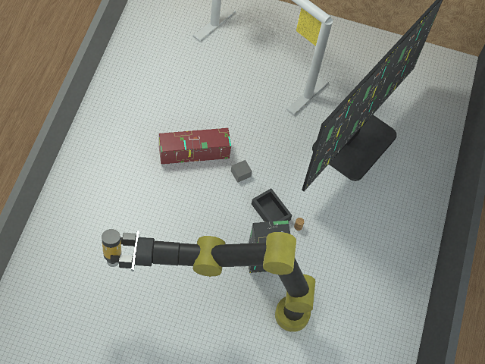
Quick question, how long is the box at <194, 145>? 20 centimeters
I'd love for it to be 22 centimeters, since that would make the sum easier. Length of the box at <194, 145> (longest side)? 20 centimeters
